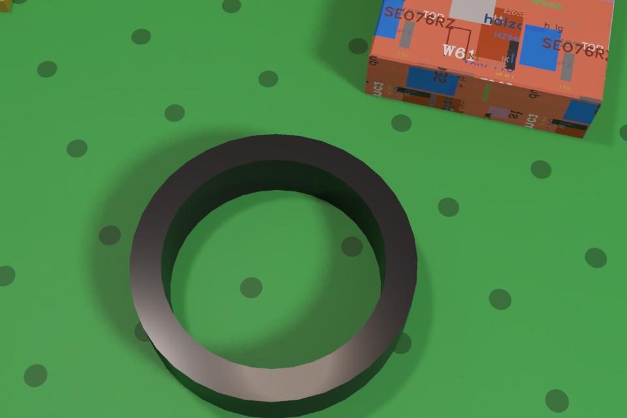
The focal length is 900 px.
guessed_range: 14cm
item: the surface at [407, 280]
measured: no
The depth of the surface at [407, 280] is 30cm.
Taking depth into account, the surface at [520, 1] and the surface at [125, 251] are 18cm apart.
